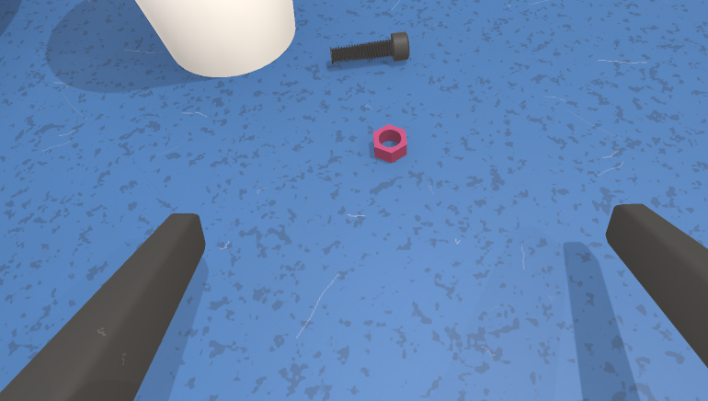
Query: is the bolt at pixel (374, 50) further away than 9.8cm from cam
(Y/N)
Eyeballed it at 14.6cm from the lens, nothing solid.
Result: Y.
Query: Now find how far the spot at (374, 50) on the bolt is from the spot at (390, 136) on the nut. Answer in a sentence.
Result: I'd say 3.5cm.
